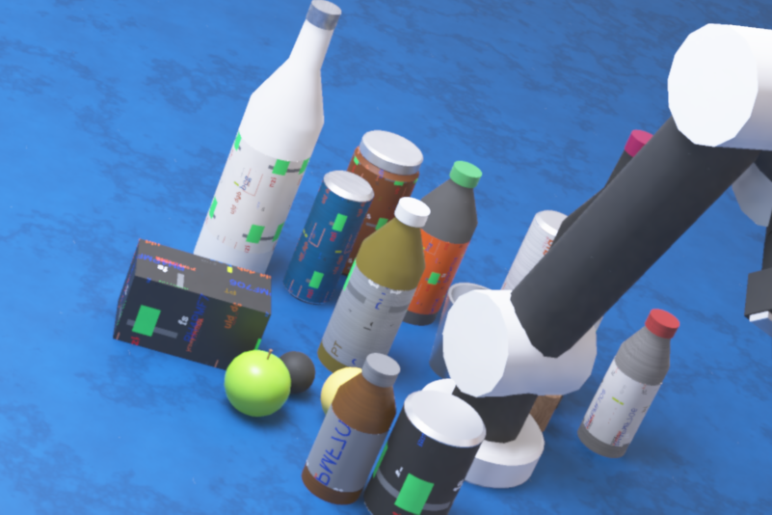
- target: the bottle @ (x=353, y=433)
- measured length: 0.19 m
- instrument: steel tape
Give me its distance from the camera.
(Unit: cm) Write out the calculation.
Physical size = 19.0 cm, as given
Opposite edges: (324, 499), (386, 356)
Apparent size = √((386 - 324)² + (499 - 356)²) = 156 px
Focal length ≈ 1820 px
Depth = focal length × physical size / apparent size = 1820 × 19.0 / 156 = 221.7 cm
